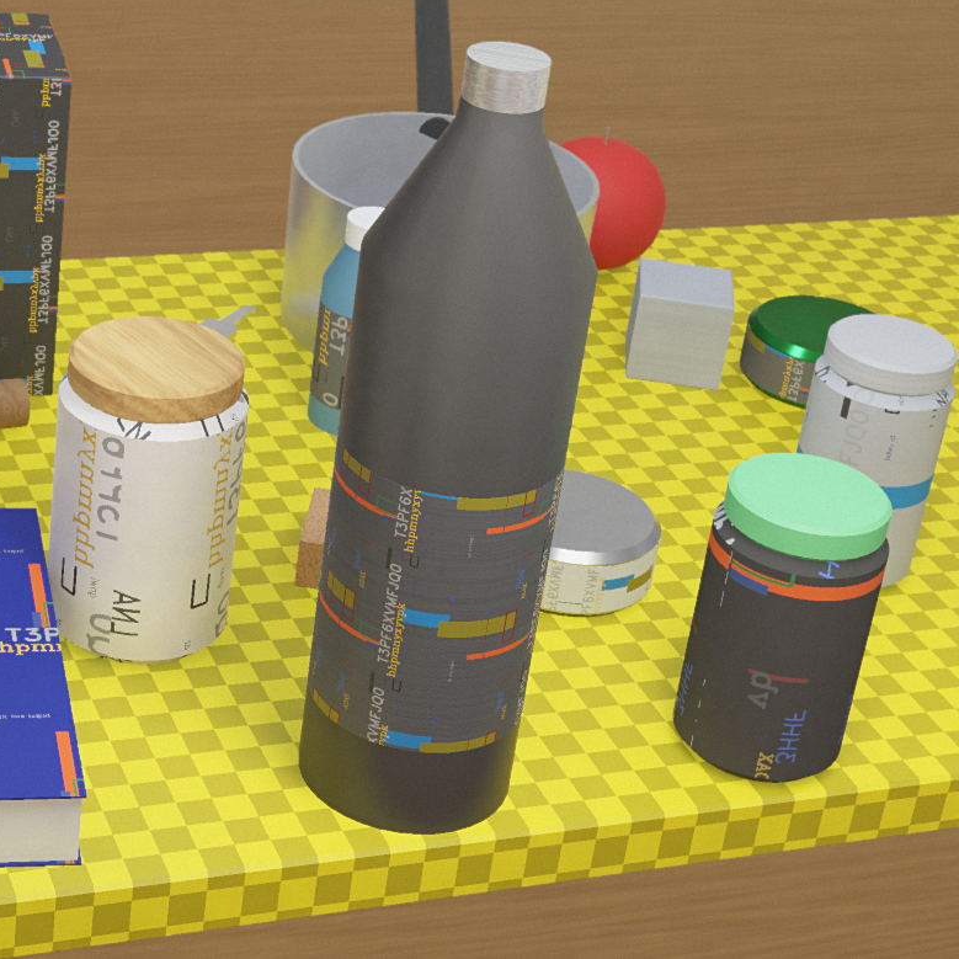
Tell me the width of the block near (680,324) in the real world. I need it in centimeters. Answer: approx. 5.4 cm
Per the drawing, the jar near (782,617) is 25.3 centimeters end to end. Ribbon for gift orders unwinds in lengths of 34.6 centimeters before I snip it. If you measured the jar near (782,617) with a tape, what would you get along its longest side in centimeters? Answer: 25.3 cm
